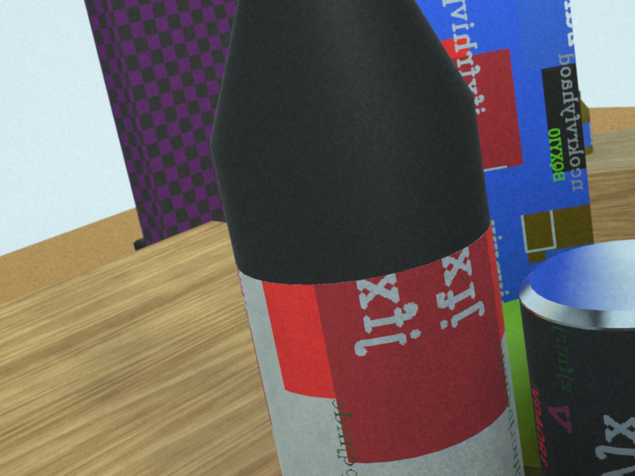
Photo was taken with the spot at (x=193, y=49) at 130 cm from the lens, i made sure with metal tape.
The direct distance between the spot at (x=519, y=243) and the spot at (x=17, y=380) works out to 35.6 cm.
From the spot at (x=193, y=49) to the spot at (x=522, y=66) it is 97.1 cm.
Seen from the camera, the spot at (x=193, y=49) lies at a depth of 130 cm.
